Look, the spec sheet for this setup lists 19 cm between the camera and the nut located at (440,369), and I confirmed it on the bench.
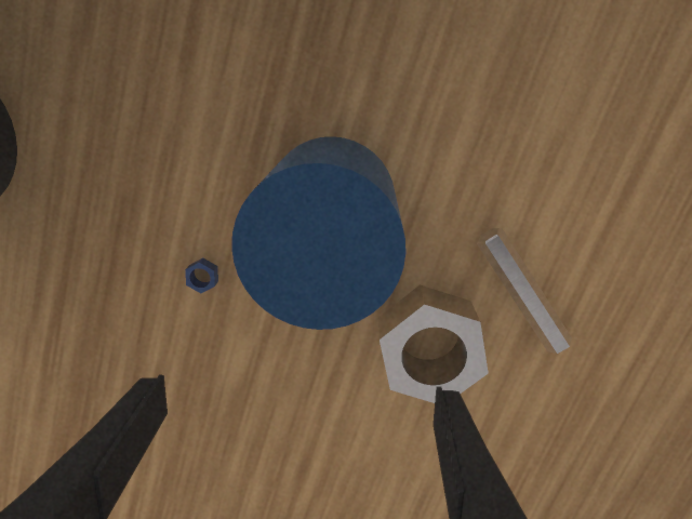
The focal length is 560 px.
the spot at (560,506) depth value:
21.6 cm.
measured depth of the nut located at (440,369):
19 cm.
